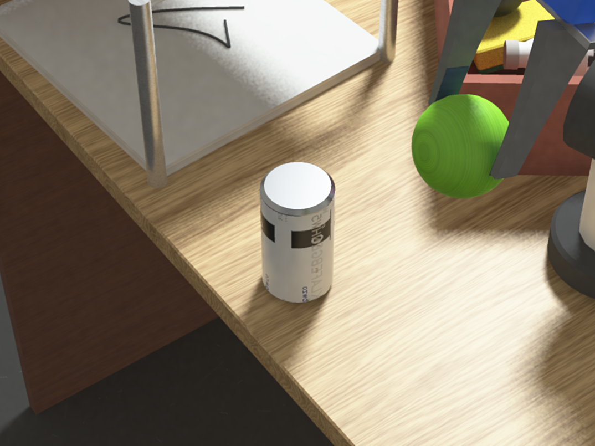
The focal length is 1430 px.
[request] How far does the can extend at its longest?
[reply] 0.13 meters.
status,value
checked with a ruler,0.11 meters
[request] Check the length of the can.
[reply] 0.11 meters.
